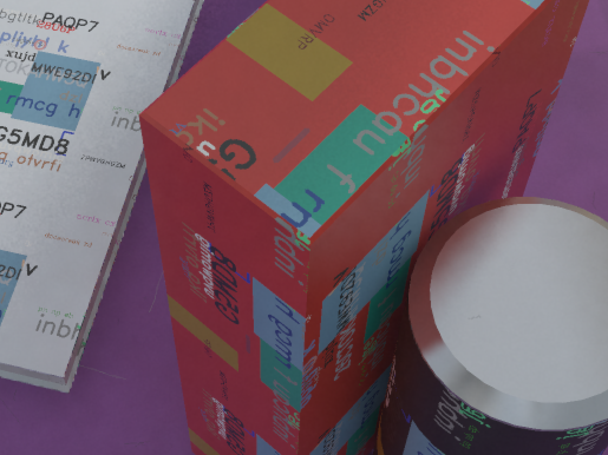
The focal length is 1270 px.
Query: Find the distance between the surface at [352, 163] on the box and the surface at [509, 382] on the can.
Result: 62 millimeters
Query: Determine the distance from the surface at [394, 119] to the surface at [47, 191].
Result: 212 millimeters
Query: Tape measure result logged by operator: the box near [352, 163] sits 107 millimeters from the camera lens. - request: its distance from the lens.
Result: 107 millimeters
